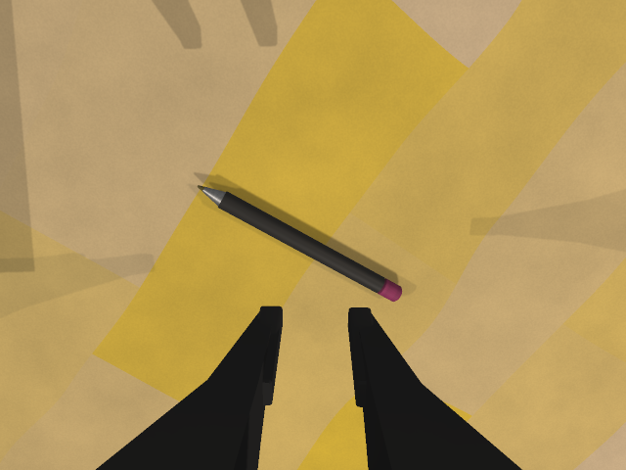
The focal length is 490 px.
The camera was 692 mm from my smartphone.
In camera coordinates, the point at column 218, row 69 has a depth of 180 mm.
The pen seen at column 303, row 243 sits 197 mm from the camera.
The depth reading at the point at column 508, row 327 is 222 mm.
